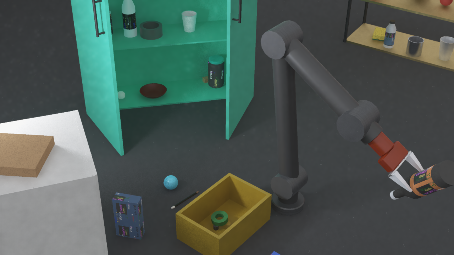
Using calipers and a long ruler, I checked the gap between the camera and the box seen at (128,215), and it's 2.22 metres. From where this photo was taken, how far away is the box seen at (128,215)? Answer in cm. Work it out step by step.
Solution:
Distance ≈ 222.0 cm, as given
So the depth is 222.0 cm.
